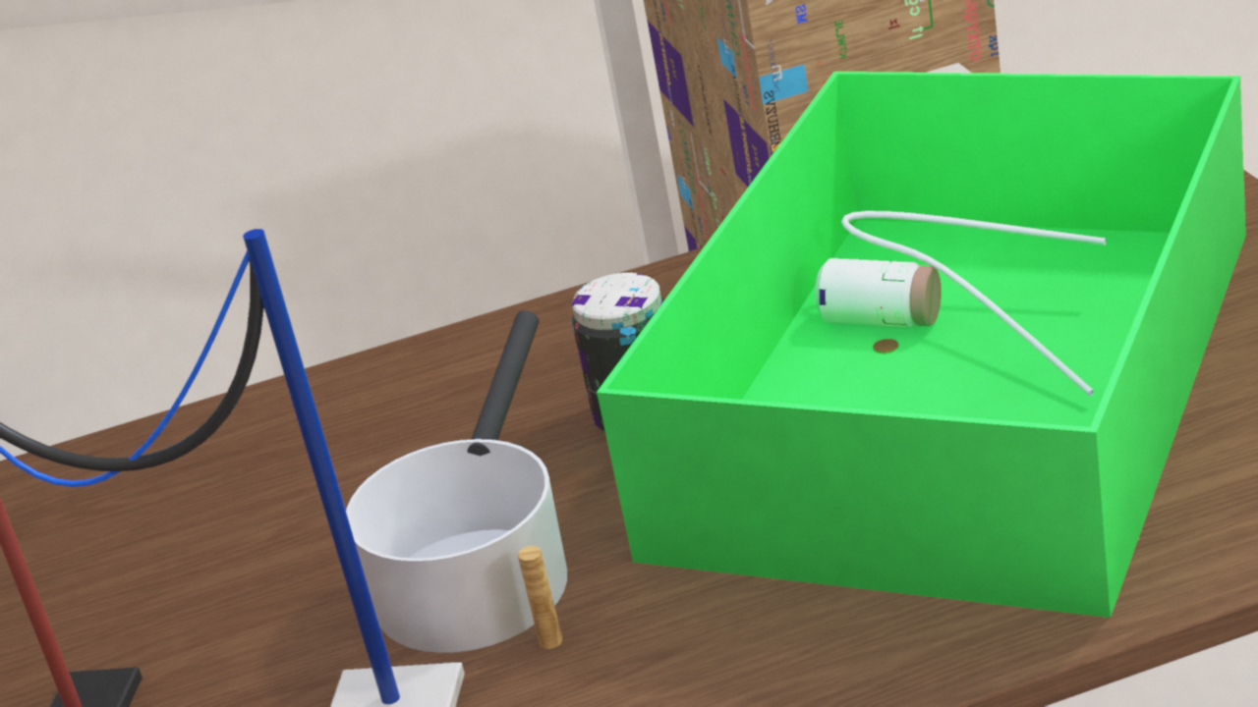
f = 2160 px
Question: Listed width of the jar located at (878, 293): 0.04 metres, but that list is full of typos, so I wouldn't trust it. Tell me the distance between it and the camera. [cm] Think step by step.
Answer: Actual size ~ 6.0 cm
Edges: (876, 325), (879, 261)
Apparent size = sqrt((879 - 876)**2 + (325 - 261)**2) = 64 px
Distance = focal length * actual size / apparent size = 2160 * 6.0 / 64 = 202.5 cm
